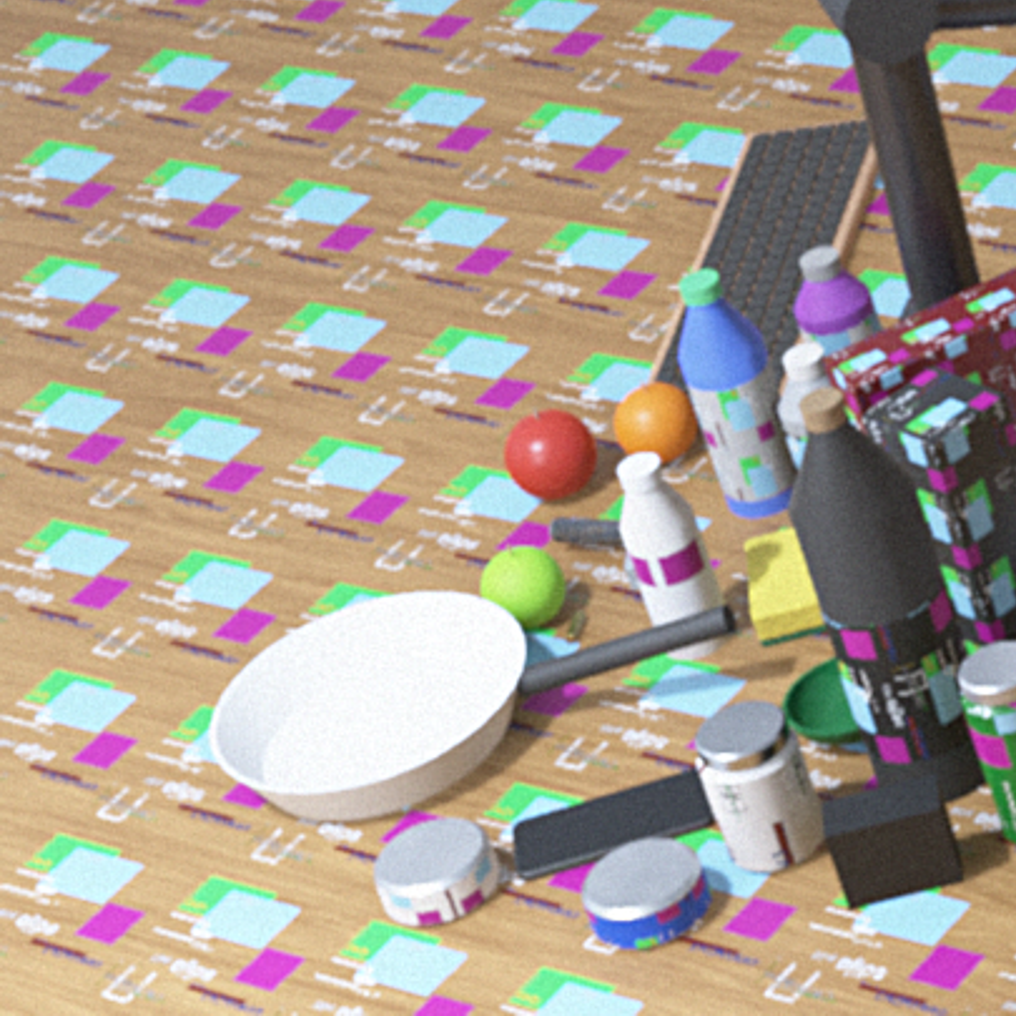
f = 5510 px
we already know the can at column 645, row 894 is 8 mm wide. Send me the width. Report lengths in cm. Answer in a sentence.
That 8 mm doesn't fit this picture. I'd estimate 8 centimetres.
